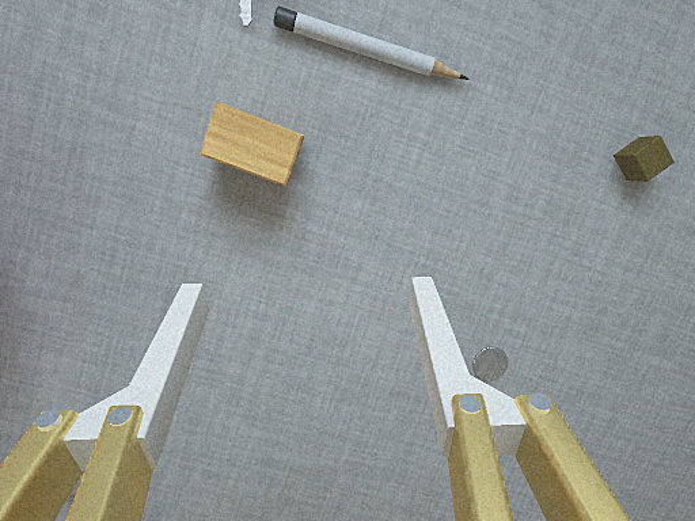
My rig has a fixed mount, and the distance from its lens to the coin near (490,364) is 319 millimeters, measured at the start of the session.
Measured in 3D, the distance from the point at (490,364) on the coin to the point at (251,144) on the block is 217 millimeters.
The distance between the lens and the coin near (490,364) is 319 millimeters.
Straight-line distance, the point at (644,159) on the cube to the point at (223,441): 330 millimeters.
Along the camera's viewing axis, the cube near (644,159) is 279 millimeters out.
